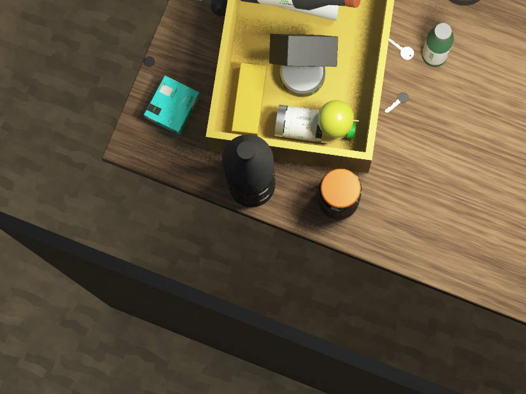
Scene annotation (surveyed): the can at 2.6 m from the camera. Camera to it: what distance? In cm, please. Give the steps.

Distance ≈ 260.0 cm (given)
Answer: 260.0 cm
